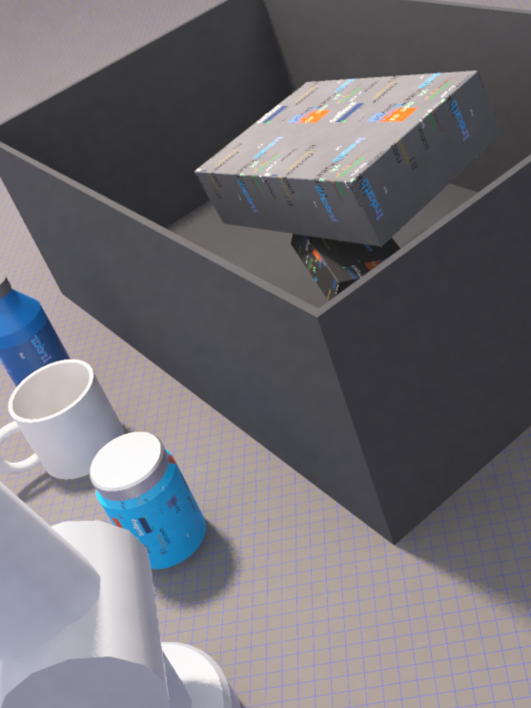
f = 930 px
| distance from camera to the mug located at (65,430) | 83.1 cm |
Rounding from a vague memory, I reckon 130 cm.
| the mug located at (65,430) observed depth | 83.1 cm |
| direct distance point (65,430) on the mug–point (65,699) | 35.6 cm |
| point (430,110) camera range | 71.3 cm |
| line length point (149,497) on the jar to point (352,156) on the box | 30.2 cm |
